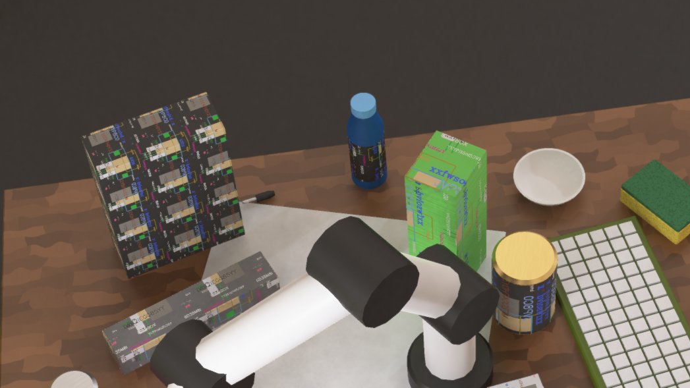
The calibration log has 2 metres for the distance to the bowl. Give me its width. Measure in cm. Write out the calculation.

Depth = 200.0 cm (as stated)
Edges: (513, 176), (584, 176)
Size in pixels = 584 - 513 = 71 px
Focal length ≈ 1610 px
Actual size = depth × size in pixels / focal length = 200.0 × 71 / 1610 = 8.8 cm
